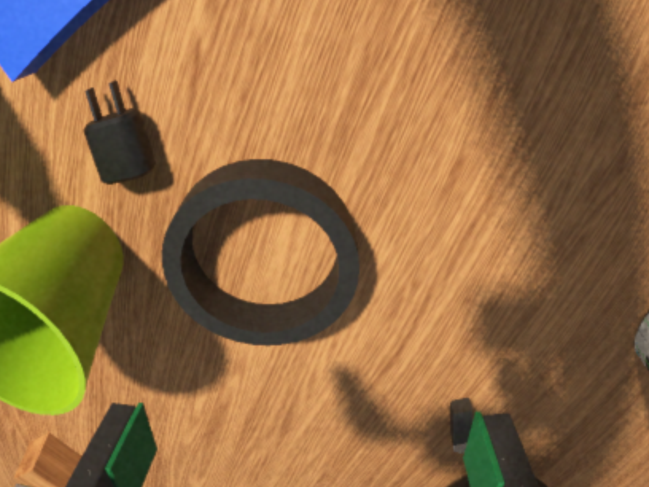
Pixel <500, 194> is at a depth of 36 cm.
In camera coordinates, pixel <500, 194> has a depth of 36 cm.
